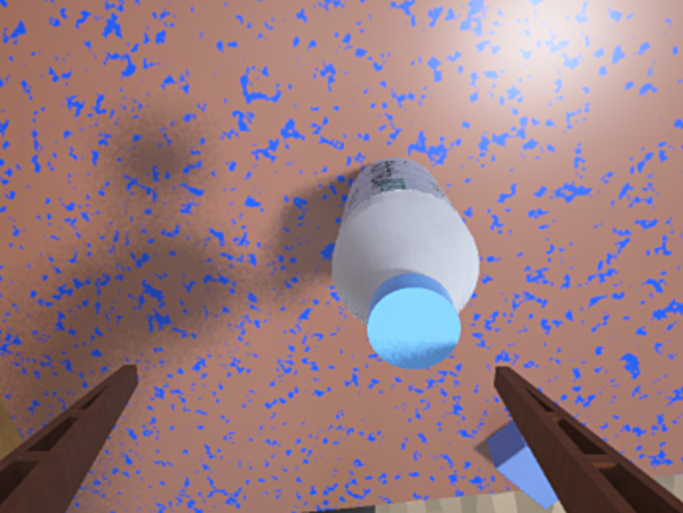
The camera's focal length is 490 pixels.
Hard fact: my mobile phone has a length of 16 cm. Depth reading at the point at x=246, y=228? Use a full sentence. The camera sees the point at x=246, y=228 at a depth of 35.1 cm.
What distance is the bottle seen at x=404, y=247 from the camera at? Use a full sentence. The distance from the camera to the bottle seen at x=404, y=247 is 18.5 cm.
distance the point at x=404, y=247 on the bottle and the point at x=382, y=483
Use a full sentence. Measured point to point, the point at x=404, y=247 on the bottle and the point at x=382, y=483 are 30.6 cm apart.
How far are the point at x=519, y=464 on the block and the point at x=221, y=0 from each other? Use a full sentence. The point at x=519, y=464 on the block and the point at x=221, y=0 are 37.9 cm apart.
